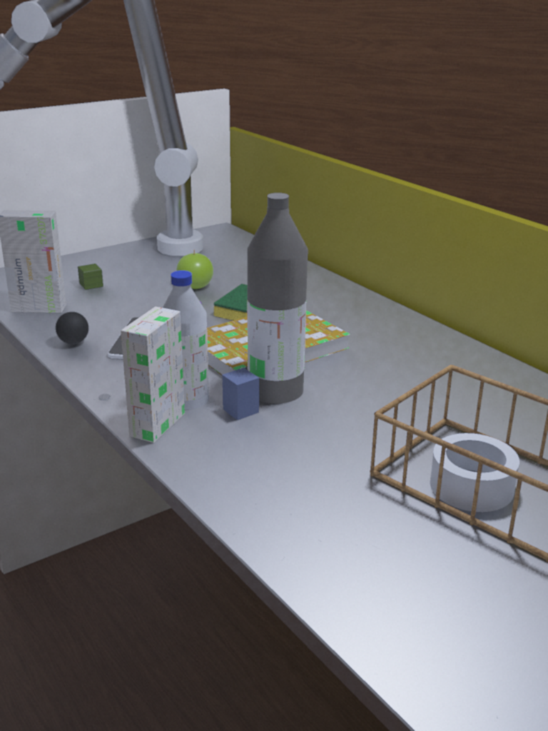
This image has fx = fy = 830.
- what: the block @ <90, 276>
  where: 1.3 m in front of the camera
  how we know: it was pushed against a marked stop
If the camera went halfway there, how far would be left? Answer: 0.65 m
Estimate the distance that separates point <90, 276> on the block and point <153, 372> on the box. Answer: 0.47 m
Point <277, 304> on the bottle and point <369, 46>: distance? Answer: 2.66 m
